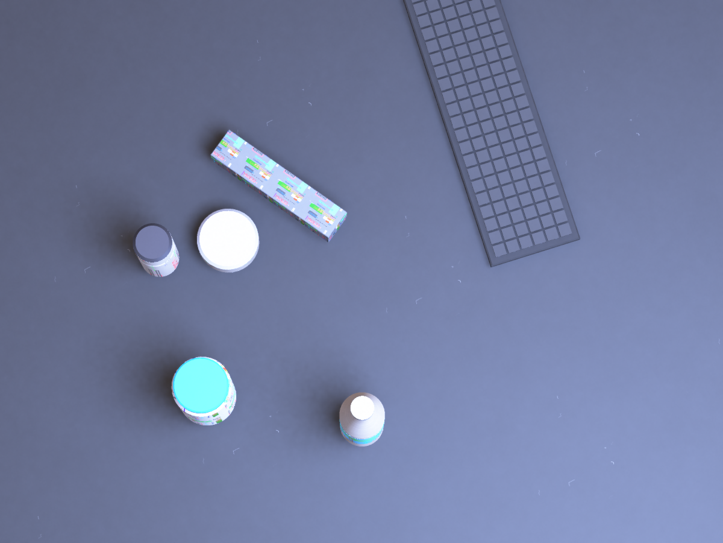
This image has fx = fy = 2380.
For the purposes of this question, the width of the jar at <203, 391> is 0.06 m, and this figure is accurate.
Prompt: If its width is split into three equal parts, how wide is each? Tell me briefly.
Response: That would be 0.02 m.

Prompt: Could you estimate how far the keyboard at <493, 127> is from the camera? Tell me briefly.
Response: Depth: 2.55 m.

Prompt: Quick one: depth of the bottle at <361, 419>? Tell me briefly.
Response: That's 2.34 m.

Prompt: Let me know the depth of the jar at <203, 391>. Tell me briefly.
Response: It's 2.4 m away.

